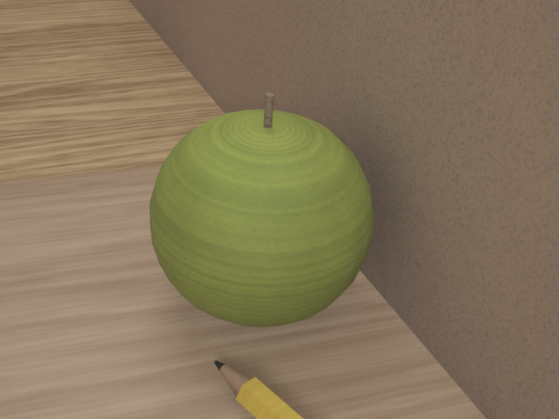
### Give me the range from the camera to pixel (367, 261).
26.6 centimetres.

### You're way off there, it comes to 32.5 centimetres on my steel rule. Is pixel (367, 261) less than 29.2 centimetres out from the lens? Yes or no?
No.

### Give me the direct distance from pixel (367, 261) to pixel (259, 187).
9 centimetres.

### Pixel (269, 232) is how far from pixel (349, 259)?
3.4 centimetres.

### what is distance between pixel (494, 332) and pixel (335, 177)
7.4 centimetres.

